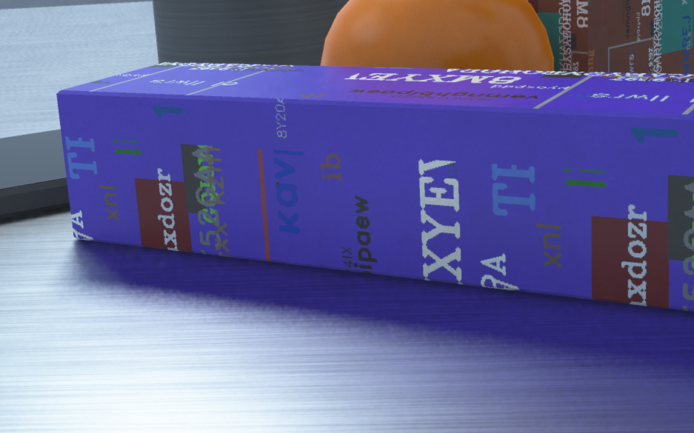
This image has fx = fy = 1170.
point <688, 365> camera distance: 203 millimeters.
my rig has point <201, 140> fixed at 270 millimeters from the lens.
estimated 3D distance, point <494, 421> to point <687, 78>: 104 millimeters.
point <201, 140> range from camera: 270 millimeters.
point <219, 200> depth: 272 millimeters.
